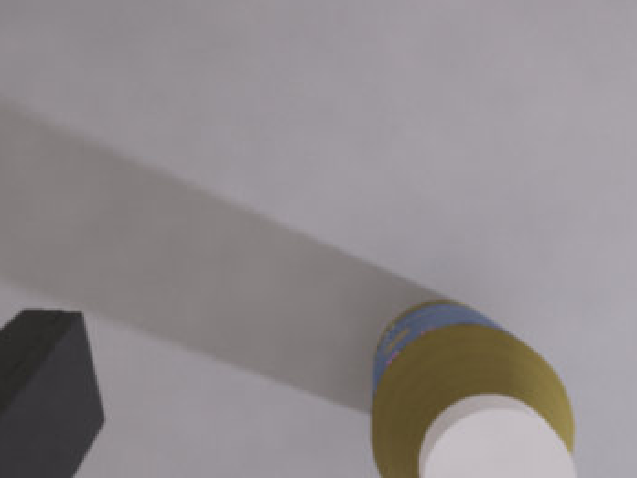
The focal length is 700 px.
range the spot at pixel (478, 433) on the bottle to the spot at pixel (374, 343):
12.9 centimetres
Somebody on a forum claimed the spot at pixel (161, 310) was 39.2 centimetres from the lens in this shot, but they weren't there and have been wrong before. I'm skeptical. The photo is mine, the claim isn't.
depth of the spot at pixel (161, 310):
26.9 centimetres
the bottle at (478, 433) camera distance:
13.3 centimetres
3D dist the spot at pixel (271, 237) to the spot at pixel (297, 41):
7.5 centimetres
